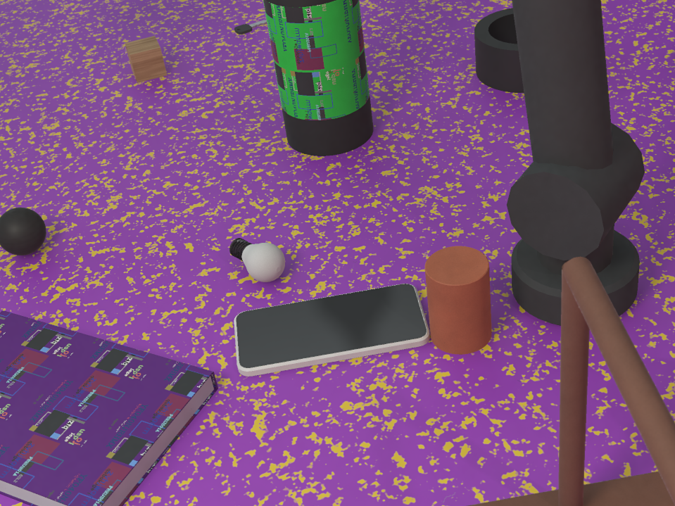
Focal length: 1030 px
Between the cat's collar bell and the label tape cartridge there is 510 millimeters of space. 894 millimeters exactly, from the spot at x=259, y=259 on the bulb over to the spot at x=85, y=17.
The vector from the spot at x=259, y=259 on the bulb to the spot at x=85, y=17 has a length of 894 millimeters.
